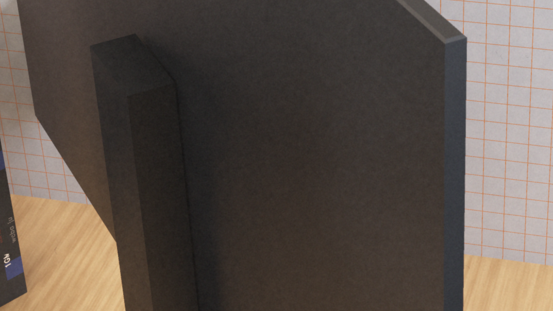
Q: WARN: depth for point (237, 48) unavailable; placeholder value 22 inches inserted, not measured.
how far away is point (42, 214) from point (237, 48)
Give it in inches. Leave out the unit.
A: 21
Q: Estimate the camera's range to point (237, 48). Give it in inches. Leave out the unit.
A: 28
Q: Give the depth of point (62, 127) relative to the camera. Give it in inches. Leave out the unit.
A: 43
